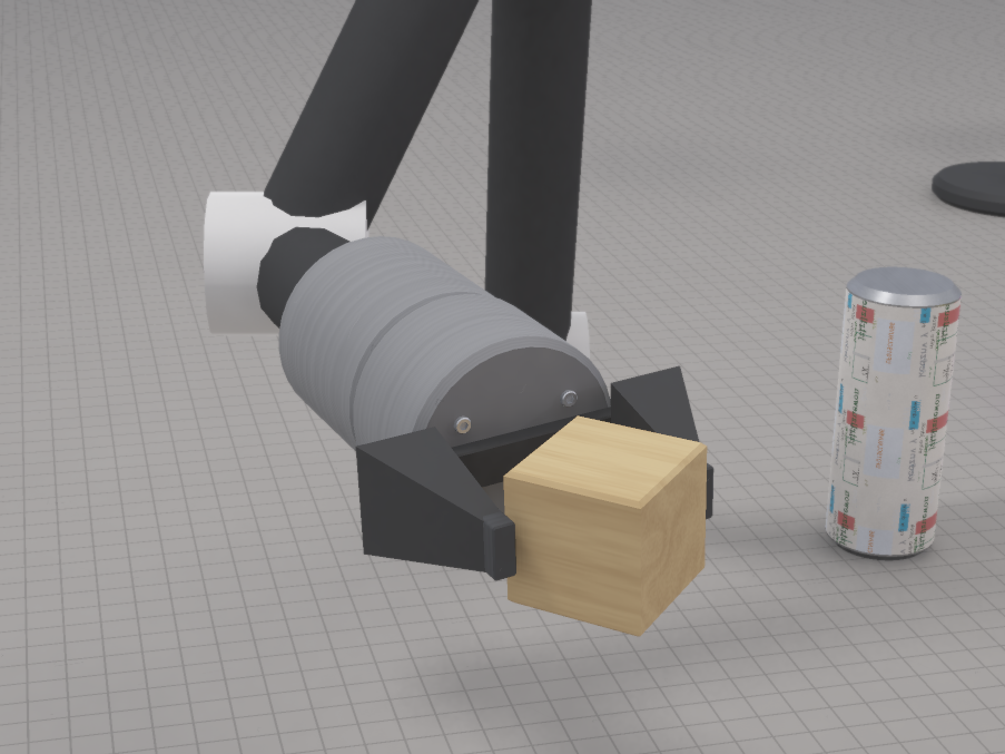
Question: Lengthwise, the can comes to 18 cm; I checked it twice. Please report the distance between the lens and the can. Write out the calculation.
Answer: Real span = 18.0 cm (your figure)
Opposite edges: (879, 560), (905, 268)
Span in the image = √((905 - 879)² + (560 - 268)²) = 293 px
Focal length ≈ 1800 px
Distance from the camera = focal length × real span / span in the image = 1800 × 18.0 / 293 = 110.6 cm
